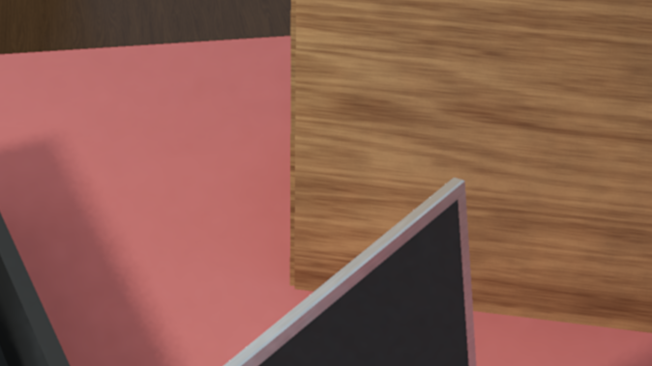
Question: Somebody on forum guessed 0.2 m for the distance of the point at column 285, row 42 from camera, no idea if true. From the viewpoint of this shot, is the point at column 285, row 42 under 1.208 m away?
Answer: no

